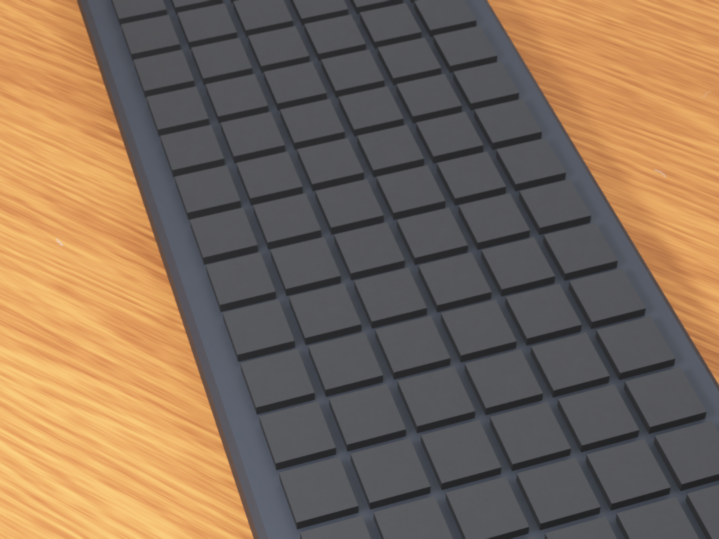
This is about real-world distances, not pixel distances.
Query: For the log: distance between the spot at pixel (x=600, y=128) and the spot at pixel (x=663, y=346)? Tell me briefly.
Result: Roughly 4.2in.
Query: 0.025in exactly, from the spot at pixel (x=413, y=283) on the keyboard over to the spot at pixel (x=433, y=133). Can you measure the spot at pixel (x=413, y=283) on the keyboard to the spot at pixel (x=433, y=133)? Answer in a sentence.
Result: I think there's been a mix-up: it looks like 2.5in, not 0.025in.
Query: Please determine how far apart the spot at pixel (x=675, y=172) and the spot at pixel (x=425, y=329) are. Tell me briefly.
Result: Close to 4.5in.
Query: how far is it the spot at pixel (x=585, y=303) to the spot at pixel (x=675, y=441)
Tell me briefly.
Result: That's roughly 2in.
